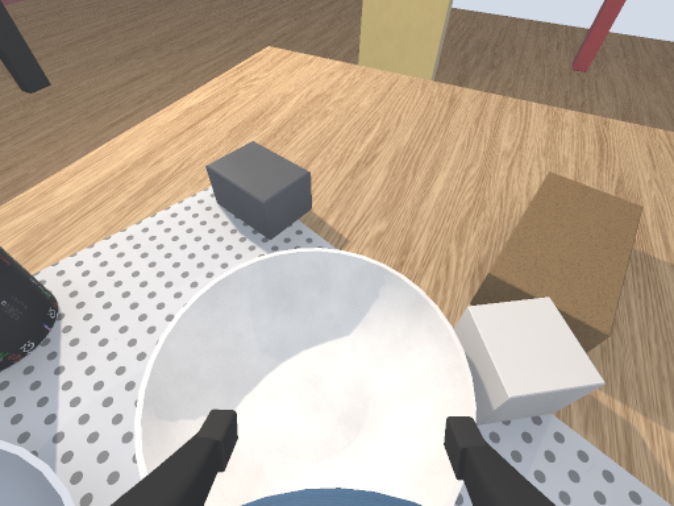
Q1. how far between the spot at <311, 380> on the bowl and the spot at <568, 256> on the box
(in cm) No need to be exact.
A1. about 21 centimeters

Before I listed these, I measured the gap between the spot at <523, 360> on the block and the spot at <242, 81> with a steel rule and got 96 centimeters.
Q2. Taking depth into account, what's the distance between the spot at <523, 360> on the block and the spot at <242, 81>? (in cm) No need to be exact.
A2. 96 centimeters

